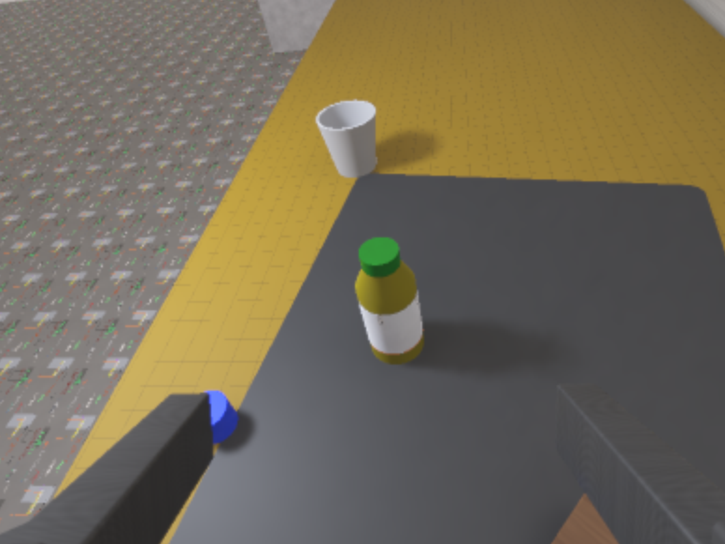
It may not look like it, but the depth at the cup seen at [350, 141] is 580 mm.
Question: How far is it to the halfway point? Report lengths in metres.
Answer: 0.29m

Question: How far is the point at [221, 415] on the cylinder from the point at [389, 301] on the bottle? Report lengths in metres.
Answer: about 0.157m

